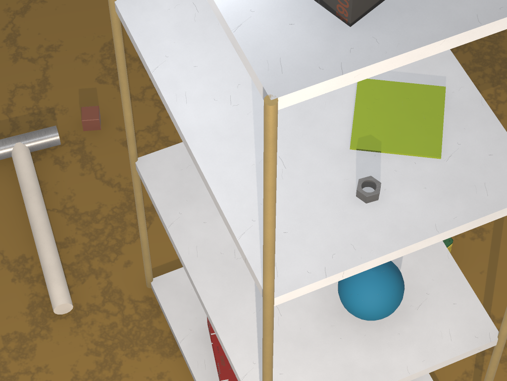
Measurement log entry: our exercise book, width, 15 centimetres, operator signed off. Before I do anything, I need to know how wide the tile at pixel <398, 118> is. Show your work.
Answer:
Distance ~ 118.1 cm
Opposite edges: (354, 113), (443, 122)
Size in pixels = sqrt((443 - 354)**2 + (122 - 113)**2) = 89 px
Focal length ~ 1340 px
True size = distance * size in pixels / focal length = 118.1 * 89 / 1340 = 7.8 cm
